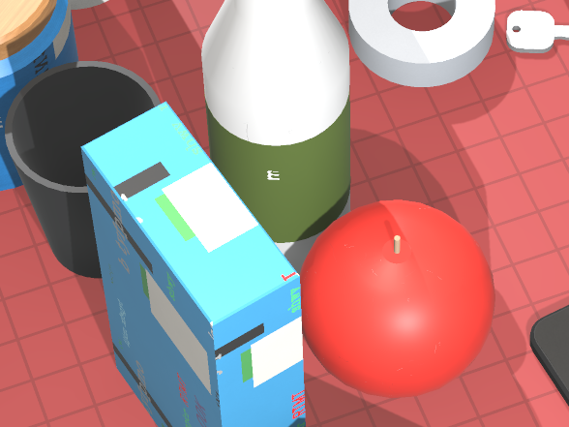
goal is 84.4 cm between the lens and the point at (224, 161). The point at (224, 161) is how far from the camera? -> 108.3 cm
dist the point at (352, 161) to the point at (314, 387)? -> 11.9 cm
